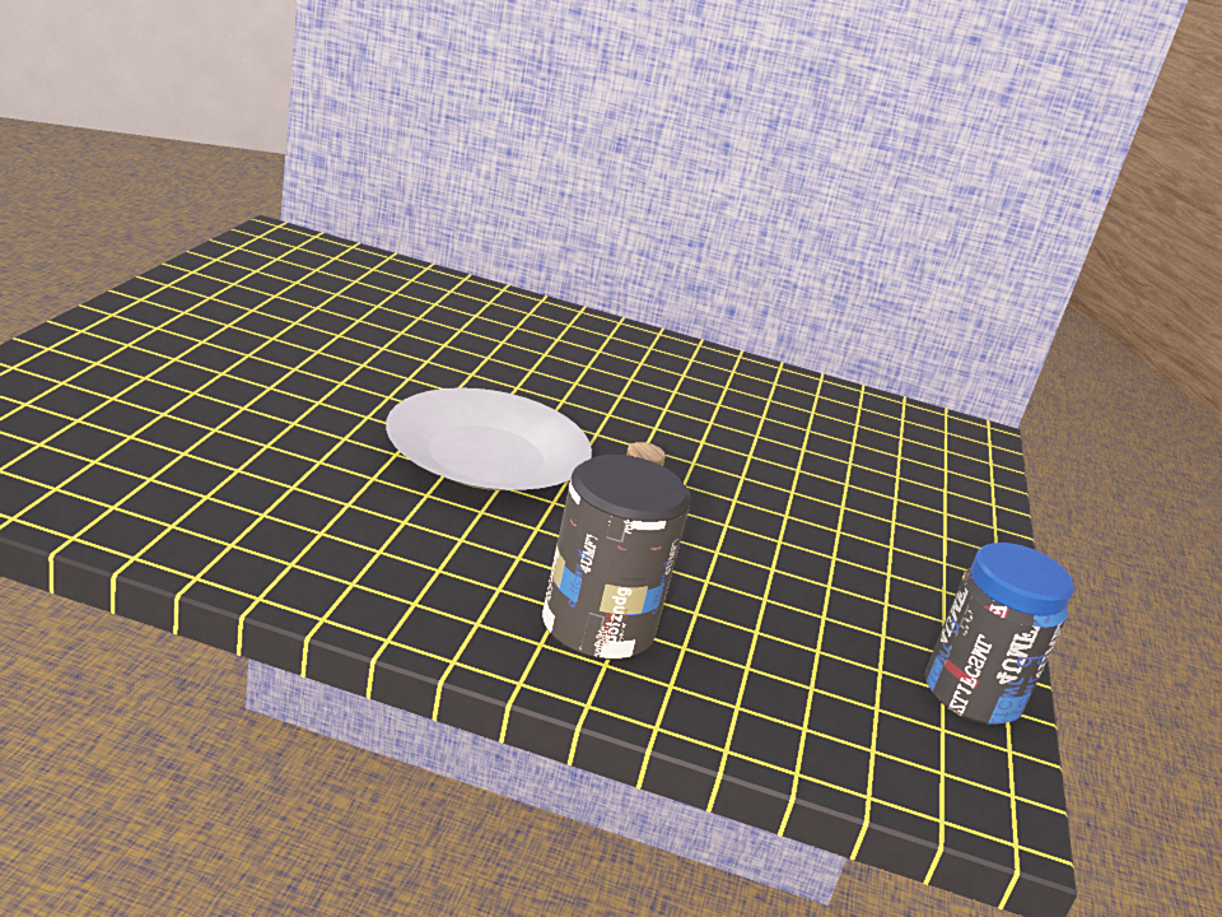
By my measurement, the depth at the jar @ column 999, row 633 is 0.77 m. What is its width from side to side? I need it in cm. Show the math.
Distance from the camera = 77.0 cm (given)
Edge pixels: (949, 614), (1049, 654)
Size in the image = sqrt((1049 - 949)**2 + (654 - 614)**2) = 108 px
Focal length ~ 1230 px
Actual size = distance from the camera * size in the image / focal length = 77.0 * 108 / 1230 = 6.8 cm
